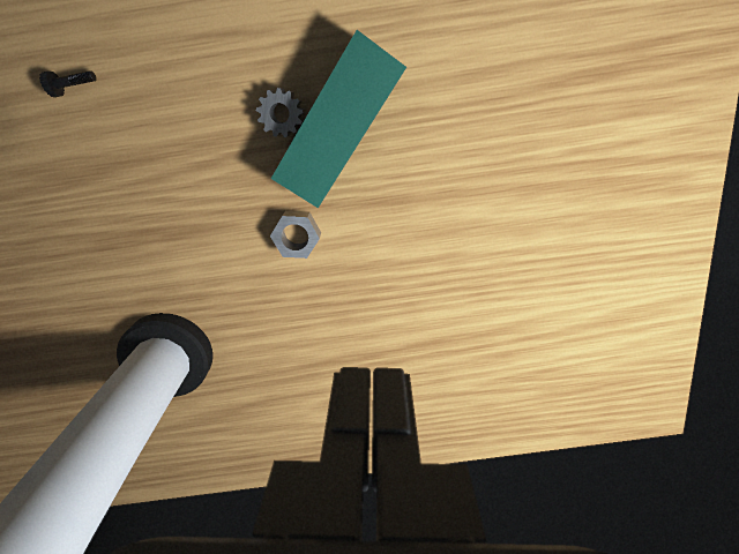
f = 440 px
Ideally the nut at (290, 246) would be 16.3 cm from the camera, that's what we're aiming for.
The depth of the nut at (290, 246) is 40.6 cm.
